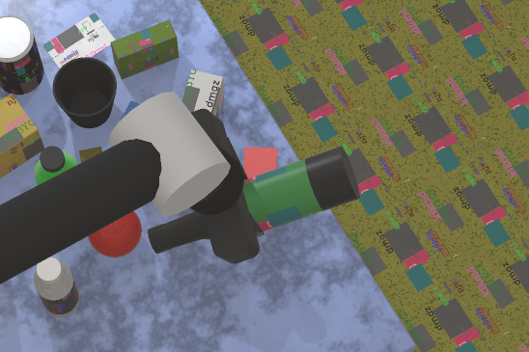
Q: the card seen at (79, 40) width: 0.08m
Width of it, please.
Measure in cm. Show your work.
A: True span ≈ 8.0 cm (given)
There's nothing to calculate: the width is 8.0 cm.
